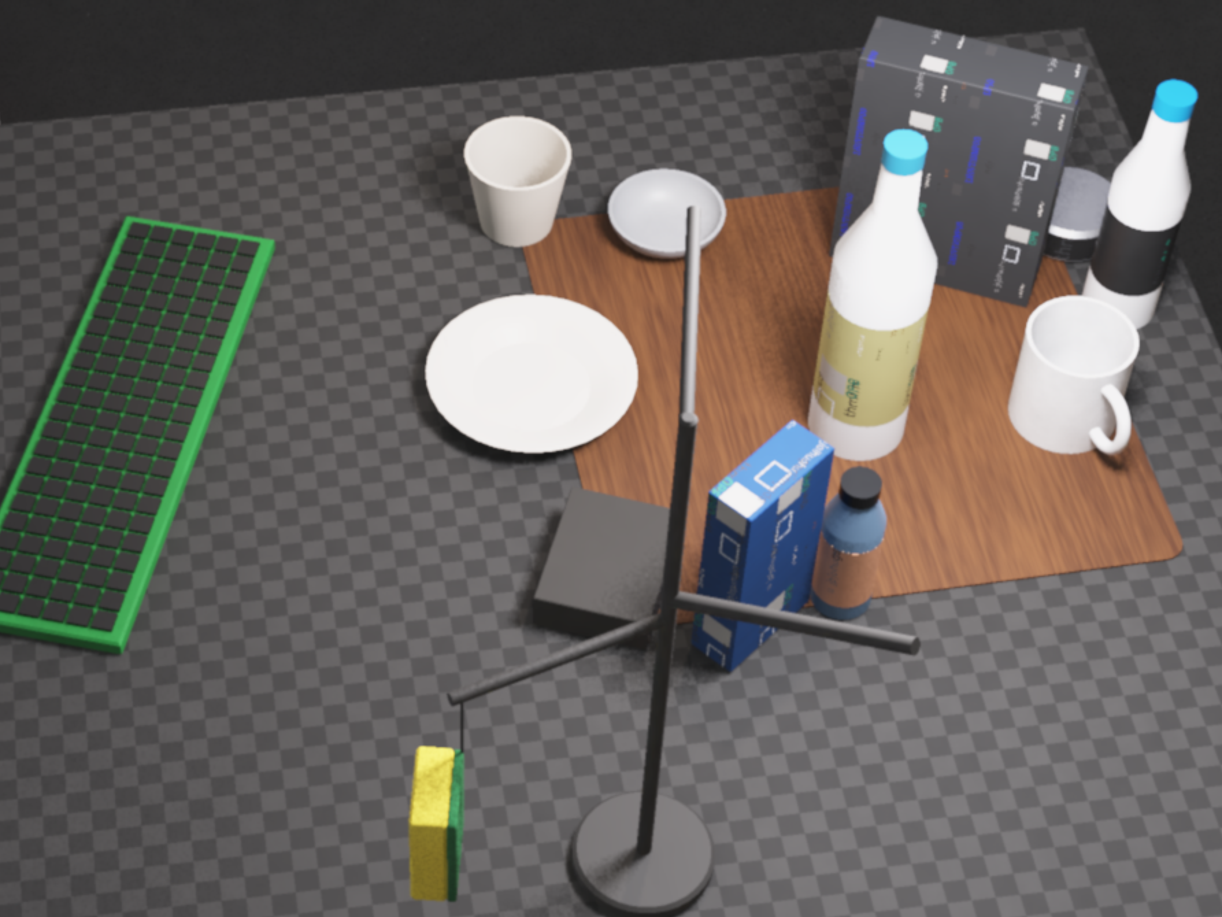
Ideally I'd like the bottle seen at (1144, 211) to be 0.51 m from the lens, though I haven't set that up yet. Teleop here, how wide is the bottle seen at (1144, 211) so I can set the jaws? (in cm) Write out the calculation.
Distance: about 209.0 cm
Edge pixels: (1110, 191), (1183, 212)
Apparent size = sqrt((1183 - 1110)^2 + (212 - 191)^2) = 76 px
Focal length: about 2660 px
Physical size = distance * apparent size / focal length = 209.0 * 76 / 2660 = 6.0 cm
